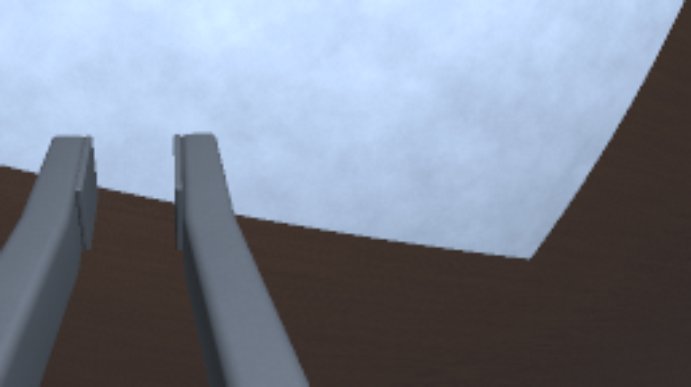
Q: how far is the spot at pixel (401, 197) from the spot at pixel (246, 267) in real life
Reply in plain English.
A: I'd say 22.8 inches.
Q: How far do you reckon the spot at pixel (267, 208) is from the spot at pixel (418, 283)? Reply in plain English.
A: About 46.8 inches.
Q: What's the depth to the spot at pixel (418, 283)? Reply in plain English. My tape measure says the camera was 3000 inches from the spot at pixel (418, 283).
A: 3000 inches can't be right. It looks like about 69.4 inches.
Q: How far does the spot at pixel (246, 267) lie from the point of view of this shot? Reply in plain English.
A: Somewhere near 4.2 inches.
